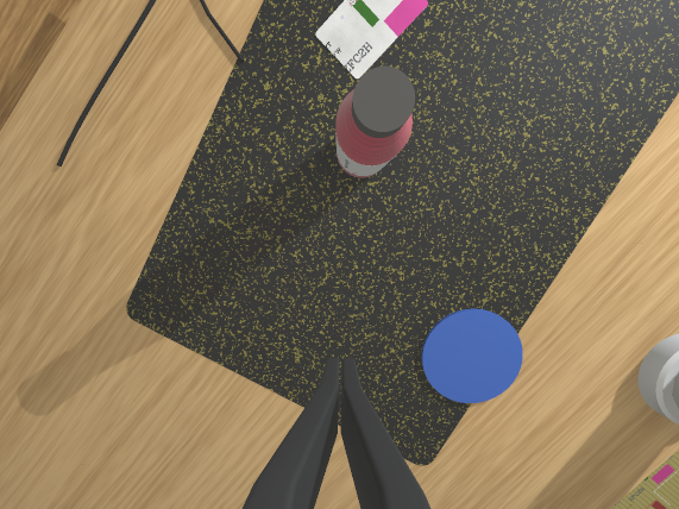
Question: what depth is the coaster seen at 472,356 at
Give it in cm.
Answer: 30.6 cm

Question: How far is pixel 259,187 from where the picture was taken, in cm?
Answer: 28.4 cm

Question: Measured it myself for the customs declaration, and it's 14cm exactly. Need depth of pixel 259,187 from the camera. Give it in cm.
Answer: 14 cm

